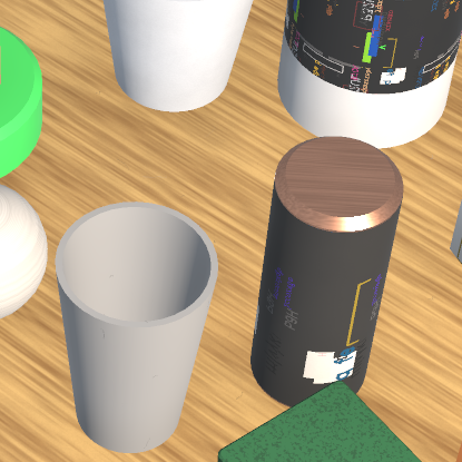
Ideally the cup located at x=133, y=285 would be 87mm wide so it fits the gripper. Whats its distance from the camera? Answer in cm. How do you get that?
Real size: about 6.1 cm
Opposite edges: (66, 336), (206, 316)
Size in pixels = sqrt((206 - 66)^2 + (336 - 316)^2) = 141 px
Focal length: about 1990 px
Depth = focal length * real size / size in pixels = 1990 * 6.1 / 141 = 86.1 cm
